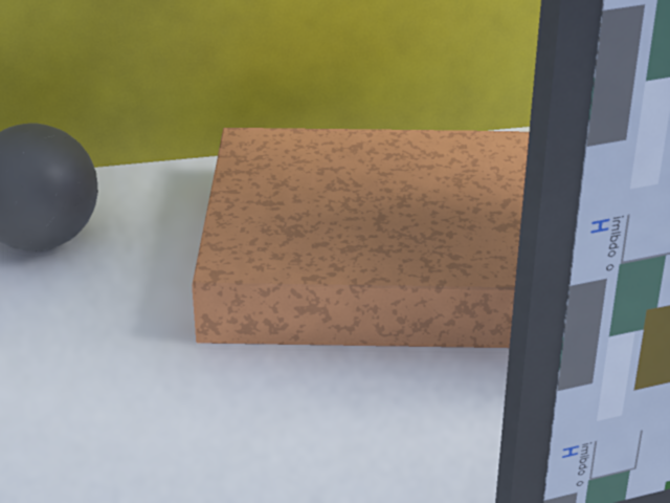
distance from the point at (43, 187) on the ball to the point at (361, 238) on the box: 13.8 centimeters
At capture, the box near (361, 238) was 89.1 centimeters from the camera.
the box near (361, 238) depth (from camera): 89.1 centimeters
